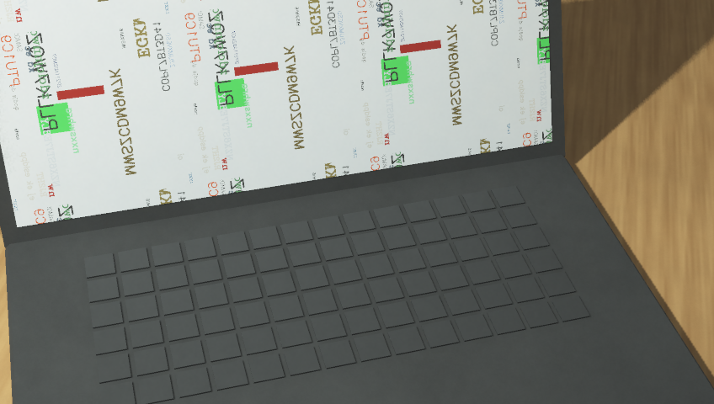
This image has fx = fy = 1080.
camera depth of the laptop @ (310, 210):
649 mm.
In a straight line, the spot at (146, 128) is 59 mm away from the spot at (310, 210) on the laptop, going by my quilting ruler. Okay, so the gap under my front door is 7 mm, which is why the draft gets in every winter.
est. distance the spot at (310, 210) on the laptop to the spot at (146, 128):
59 mm.
